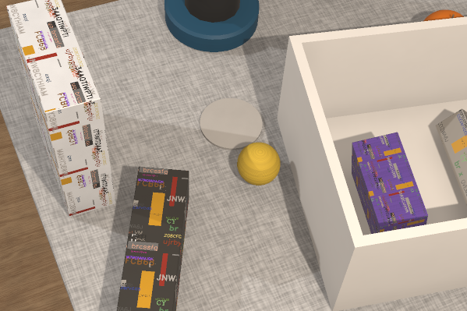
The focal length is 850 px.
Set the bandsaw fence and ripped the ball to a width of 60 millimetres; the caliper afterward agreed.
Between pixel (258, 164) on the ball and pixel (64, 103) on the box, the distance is 306 millimetres.
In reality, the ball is 60 millimetres wide.
